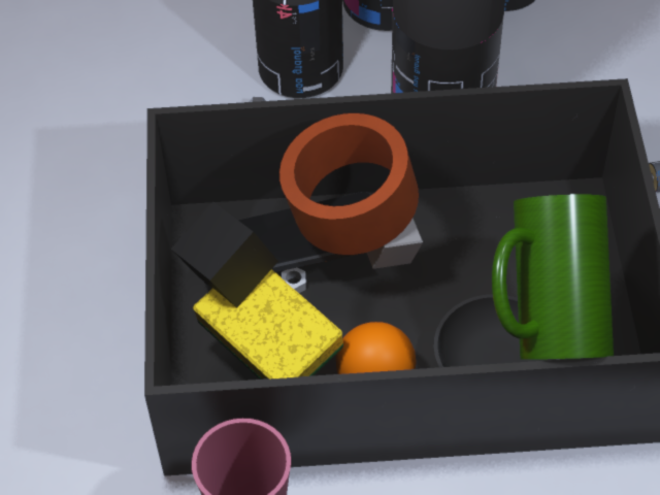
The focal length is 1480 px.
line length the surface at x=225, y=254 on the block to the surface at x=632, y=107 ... 34.2 cm
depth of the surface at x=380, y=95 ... 116.8 cm
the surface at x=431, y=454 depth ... 111 cm
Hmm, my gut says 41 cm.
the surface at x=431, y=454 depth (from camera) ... 111 cm
